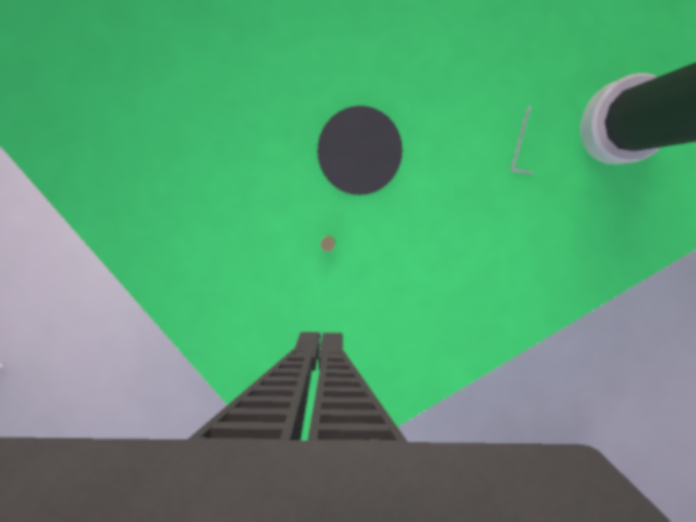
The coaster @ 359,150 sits 357mm from the camera.
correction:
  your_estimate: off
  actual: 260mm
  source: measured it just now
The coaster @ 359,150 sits 260mm from the camera.
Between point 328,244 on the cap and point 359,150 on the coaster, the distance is 83mm.
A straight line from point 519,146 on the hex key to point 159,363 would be 1136mm long.
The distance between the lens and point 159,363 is 999mm.
